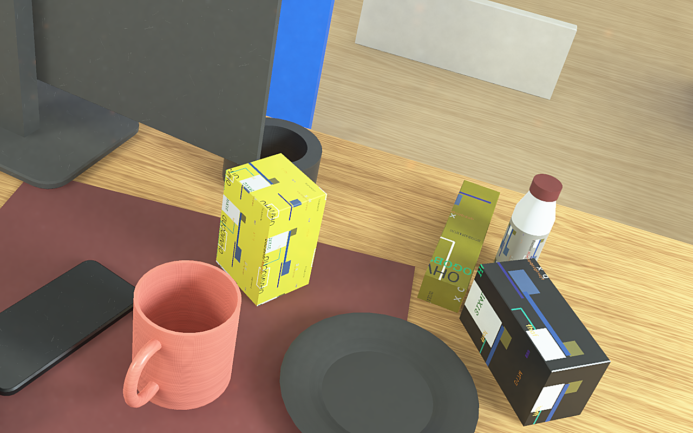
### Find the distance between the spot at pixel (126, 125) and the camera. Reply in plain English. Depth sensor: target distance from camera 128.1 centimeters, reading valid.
Seen from the camera, the spot at pixel (126, 125) lies at a depth of 128.1 centimeters.

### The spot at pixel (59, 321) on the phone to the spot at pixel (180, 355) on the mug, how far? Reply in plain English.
Going straight from the spot at pixel (59, 321) on the phone to the spot at pixel (180, 355) on the mug covers 19.9 centimeters.

